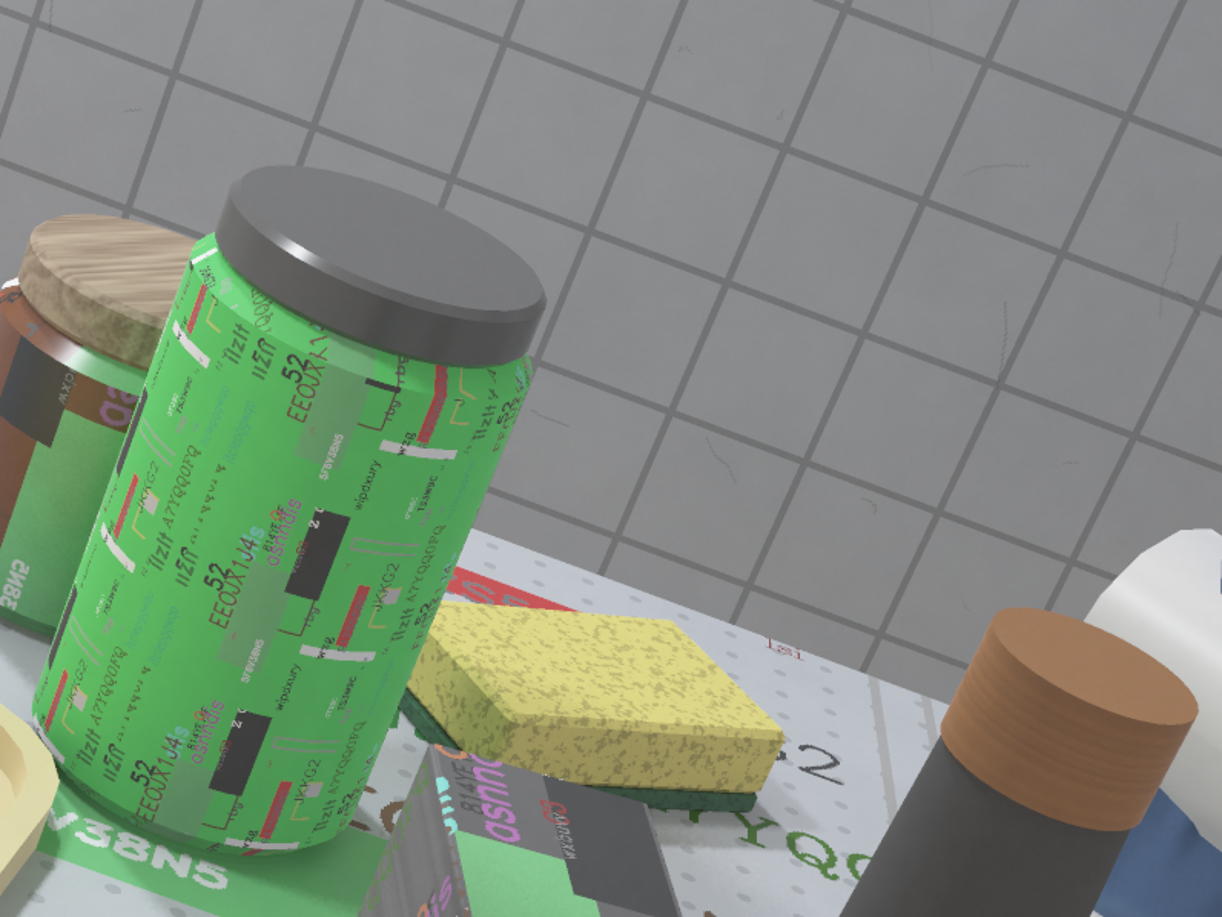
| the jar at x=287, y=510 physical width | 84 millimetres |
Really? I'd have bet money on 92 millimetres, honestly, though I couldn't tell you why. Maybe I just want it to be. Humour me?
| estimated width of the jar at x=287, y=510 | 84 millimetres |
